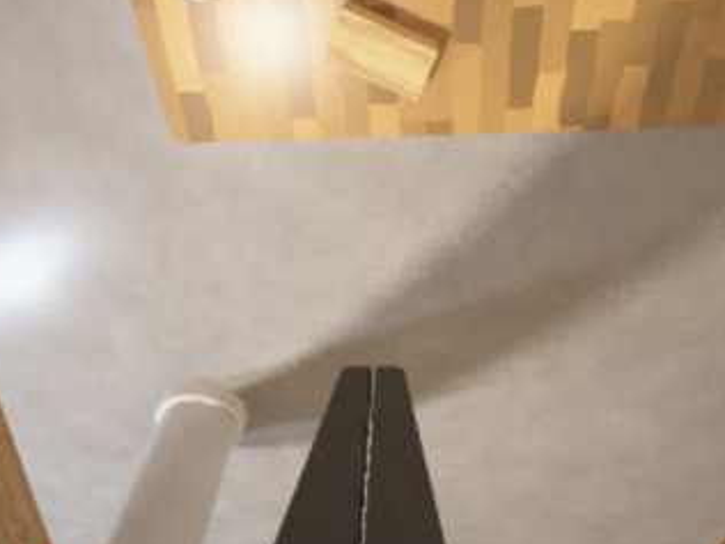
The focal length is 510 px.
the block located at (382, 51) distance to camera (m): 0.31
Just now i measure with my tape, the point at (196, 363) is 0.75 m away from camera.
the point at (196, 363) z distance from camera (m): 0.75
